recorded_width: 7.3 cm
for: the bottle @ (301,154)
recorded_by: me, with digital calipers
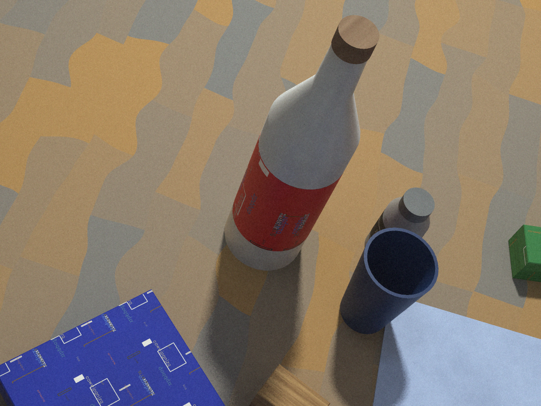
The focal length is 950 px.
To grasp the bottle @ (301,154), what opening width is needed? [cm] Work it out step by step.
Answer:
Physical span = 7.3 cm (from the question)
So the width is 7.3 cm.
